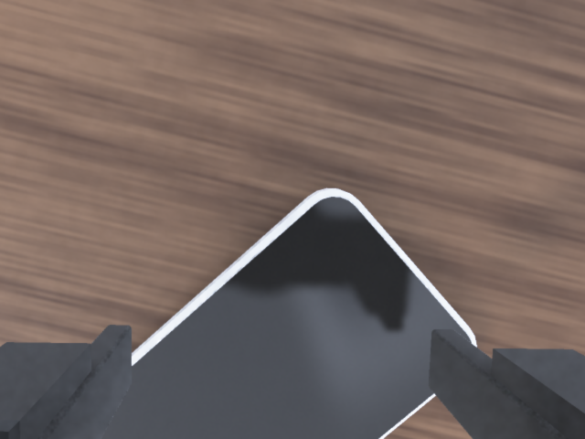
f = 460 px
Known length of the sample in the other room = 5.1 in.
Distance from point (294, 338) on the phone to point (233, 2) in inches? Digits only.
4
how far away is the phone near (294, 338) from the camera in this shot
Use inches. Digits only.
5.6
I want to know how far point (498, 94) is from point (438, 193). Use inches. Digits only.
1.4
